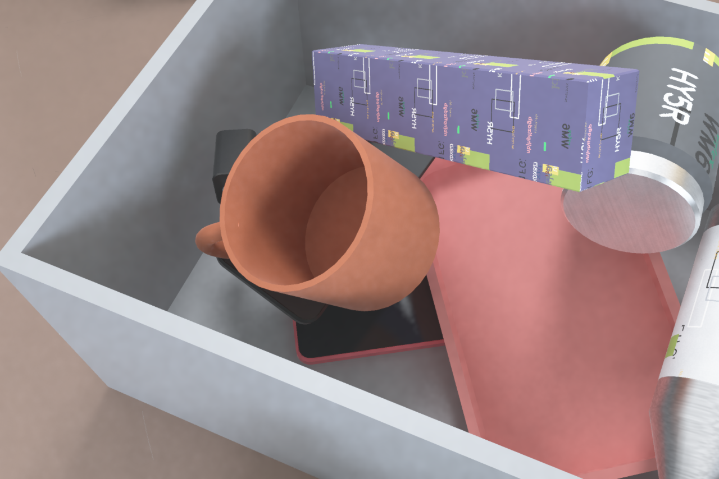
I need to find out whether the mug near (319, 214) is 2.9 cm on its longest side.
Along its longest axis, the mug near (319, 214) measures 11.5 cm.
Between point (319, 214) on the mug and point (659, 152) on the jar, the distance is 18.5 cm.
